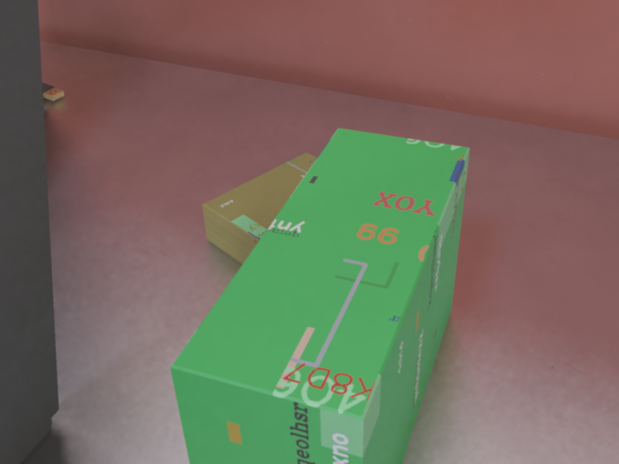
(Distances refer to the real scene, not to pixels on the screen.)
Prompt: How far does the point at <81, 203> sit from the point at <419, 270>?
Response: Roughly 29.7 centimeters

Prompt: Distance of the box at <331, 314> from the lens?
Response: Roughly 24.7 centimeters

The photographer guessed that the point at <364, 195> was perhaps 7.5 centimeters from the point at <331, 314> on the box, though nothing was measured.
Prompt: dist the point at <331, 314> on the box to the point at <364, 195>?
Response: Roughly 7.4 centimeters

